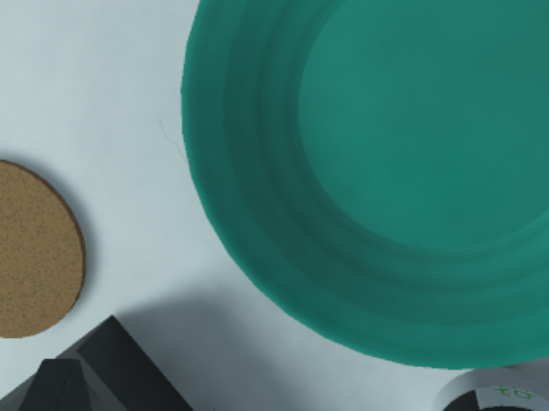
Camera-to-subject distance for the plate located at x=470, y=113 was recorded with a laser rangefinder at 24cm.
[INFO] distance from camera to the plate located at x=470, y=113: 24cm
